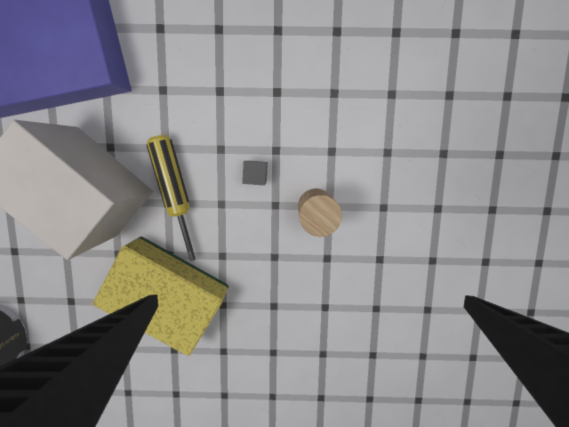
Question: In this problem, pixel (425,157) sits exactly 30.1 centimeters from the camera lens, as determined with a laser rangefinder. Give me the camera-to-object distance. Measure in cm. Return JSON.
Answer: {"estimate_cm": 30.1}

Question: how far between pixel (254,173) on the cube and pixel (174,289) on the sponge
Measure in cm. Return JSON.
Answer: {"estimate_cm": 12}

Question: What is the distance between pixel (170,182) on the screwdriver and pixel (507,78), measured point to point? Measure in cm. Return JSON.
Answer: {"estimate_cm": 29.9}

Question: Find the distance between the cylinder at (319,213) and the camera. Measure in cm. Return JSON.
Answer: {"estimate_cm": 26.1}

